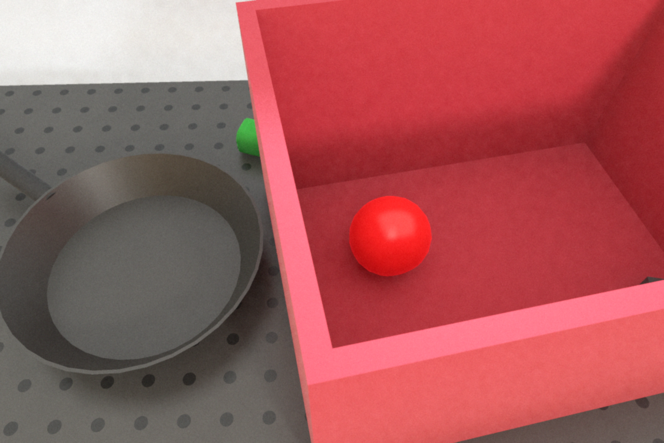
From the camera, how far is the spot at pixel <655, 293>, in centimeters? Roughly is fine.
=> 24 cm
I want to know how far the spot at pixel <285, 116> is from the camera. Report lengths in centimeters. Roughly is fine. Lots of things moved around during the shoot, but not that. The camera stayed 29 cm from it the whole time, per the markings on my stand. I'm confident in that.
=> 29 cm
